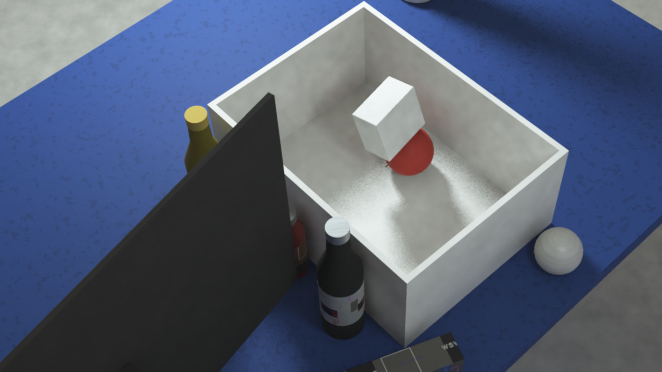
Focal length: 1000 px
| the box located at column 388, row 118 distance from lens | 1.4 meters. |
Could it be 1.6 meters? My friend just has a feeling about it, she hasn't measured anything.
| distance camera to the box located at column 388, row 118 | 1.4 meters. |
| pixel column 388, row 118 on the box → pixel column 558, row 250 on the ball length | 0.3 meters. |
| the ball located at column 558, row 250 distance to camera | 1.4 meters. |
